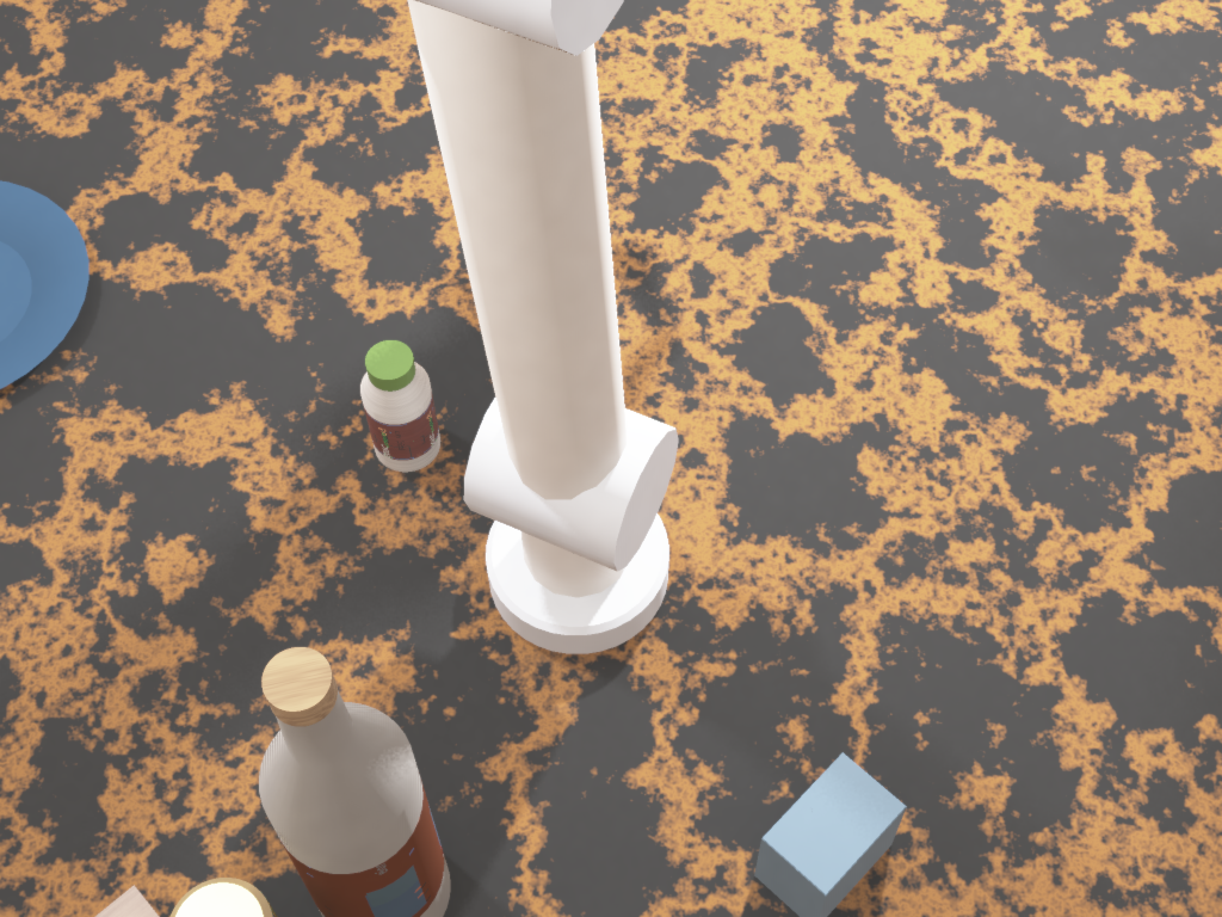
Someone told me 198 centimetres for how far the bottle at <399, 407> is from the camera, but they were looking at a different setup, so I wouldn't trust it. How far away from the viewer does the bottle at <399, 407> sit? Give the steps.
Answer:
Real size ≈ 4.4 cm
Edges: (365, 413), (432, 398)
Apparent size = √((432 − 365)² + (413 − 398)²) = 69 px
Focal length ≈ 1700 px
Distance = focal length × real size / apparent size = 1700 × 4.4 / 69 = 108.4 cm
